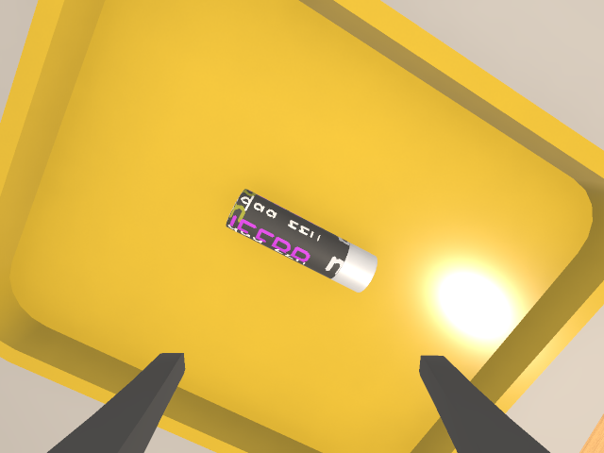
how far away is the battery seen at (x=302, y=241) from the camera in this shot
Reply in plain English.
Approximately 13 cm.

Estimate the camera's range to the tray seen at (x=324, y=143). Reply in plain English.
The camera is 14 cm from the tray seen at (x=324, y=143).

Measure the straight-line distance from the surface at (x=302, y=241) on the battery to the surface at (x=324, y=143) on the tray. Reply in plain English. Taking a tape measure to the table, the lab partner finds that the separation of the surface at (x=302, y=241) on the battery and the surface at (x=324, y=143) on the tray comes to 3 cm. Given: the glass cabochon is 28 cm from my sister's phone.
3 cm

